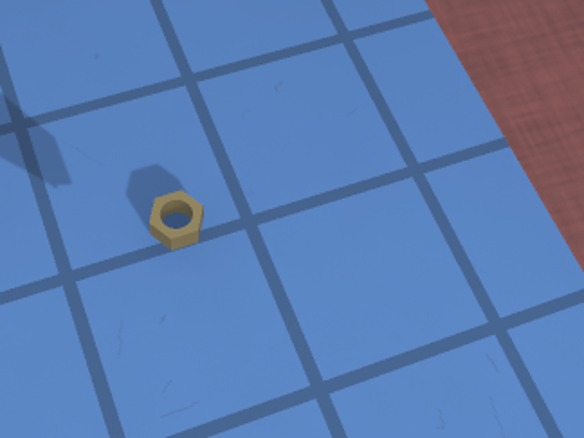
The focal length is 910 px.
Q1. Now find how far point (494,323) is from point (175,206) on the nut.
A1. about 3.5 in

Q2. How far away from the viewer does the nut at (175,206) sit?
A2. about 9.4 in

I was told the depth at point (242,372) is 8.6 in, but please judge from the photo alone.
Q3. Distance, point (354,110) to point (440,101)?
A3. about 1 in

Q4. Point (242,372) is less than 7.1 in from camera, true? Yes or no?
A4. no

